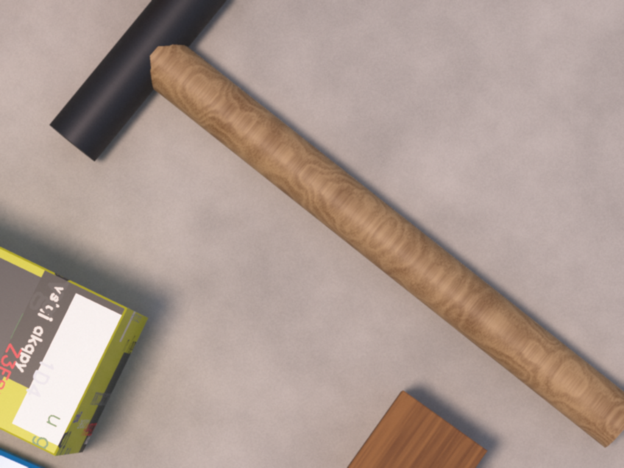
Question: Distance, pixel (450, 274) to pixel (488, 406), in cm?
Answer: ~6.6 cm

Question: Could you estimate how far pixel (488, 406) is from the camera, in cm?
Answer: Somewhere near 78.5 cm.

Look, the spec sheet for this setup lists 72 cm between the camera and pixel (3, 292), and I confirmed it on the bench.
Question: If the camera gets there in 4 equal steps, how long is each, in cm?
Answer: That comes to 18 cm.

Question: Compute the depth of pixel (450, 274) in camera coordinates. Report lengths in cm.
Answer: That's 76.7 cm.

